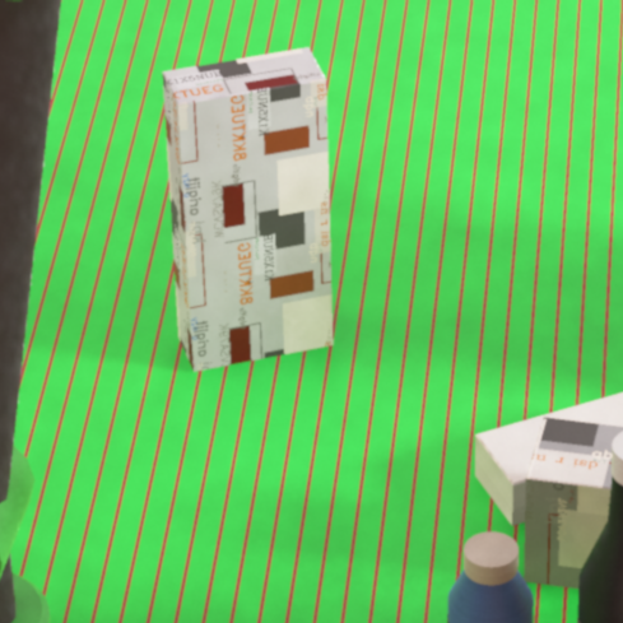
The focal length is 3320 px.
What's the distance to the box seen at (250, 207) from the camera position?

Maybe 2.08m.

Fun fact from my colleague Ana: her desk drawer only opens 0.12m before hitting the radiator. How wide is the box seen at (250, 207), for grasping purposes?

Something like 0.1m.

